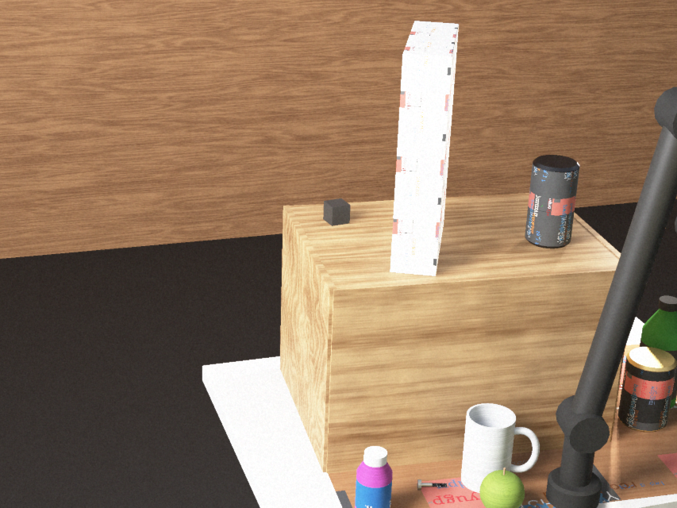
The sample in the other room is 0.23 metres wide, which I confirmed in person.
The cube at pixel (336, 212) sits 1.81 metres from the camera.
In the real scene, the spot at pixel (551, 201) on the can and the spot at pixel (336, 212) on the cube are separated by 0.31 metres, point to point.
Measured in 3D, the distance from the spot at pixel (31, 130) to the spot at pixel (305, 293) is 2.16 metres.
